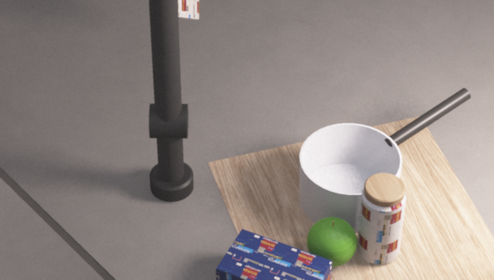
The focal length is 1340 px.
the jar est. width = 0.07 m
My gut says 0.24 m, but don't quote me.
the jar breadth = 0.07 m
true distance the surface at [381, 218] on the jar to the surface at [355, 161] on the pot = 0.25 m
